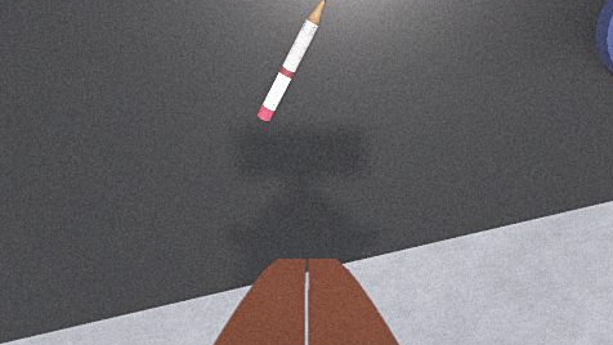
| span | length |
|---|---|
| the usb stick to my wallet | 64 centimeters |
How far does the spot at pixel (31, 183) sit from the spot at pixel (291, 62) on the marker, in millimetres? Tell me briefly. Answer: Roughly 276 mm in a straight line.
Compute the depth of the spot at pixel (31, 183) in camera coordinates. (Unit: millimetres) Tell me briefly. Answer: About 440 mm from the camera.
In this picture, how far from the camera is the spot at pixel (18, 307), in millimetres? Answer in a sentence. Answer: I'd estimate 500 mm.
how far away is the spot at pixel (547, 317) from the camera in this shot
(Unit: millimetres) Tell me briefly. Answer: 1209 mm from the camera.
